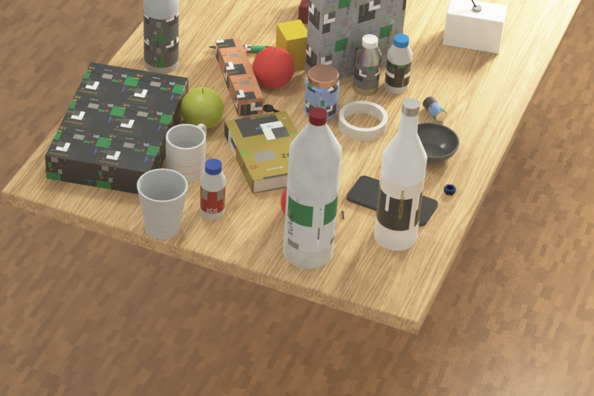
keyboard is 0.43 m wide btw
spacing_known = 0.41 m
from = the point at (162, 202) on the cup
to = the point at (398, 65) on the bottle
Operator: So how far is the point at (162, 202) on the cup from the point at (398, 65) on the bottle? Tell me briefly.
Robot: Straight line: 0.41 m.
